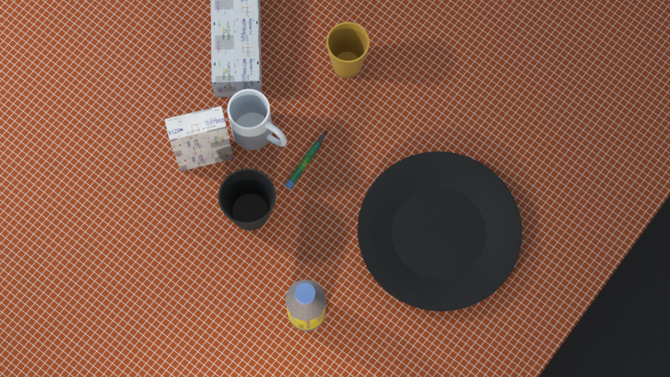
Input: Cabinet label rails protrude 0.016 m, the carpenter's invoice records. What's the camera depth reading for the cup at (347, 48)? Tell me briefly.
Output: 2.4 m.
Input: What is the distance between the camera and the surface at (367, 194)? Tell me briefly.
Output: Approximately 2.32 m.
